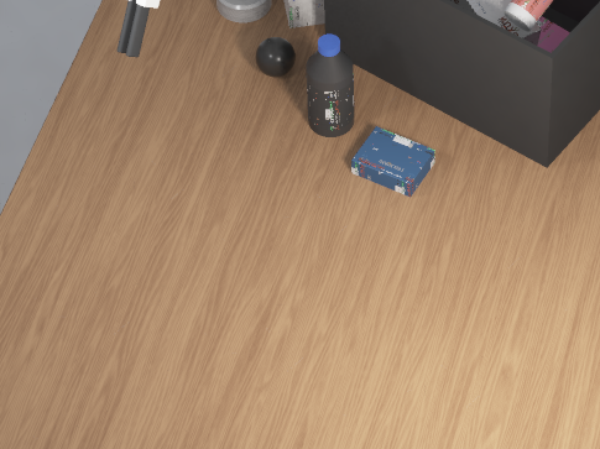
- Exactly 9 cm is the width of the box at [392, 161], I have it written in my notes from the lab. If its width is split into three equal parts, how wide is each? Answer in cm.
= 3
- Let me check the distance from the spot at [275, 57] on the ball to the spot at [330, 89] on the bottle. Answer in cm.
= 13
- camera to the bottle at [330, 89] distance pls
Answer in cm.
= 355
